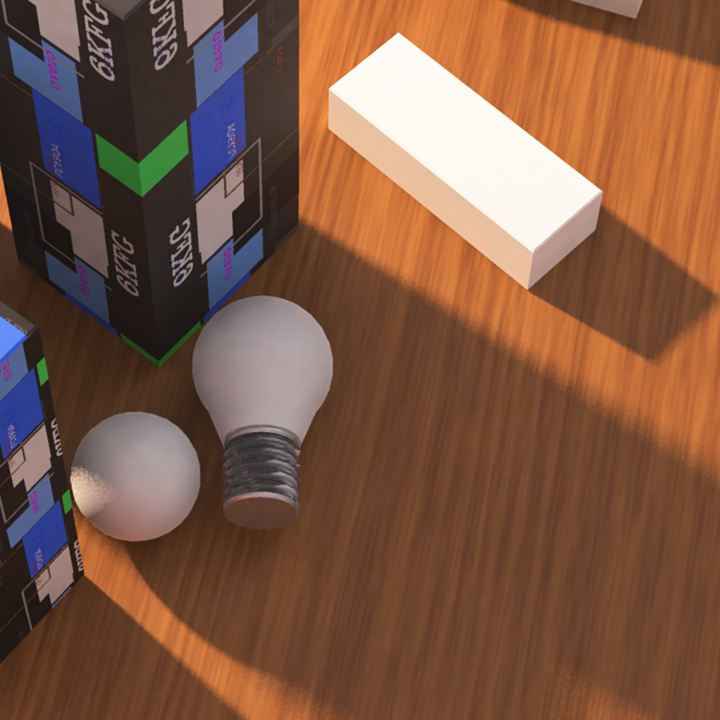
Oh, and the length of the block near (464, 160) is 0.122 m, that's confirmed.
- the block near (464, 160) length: 0.122 m.
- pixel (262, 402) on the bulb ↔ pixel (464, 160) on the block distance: 0.152 m.
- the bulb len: 0.09 m.
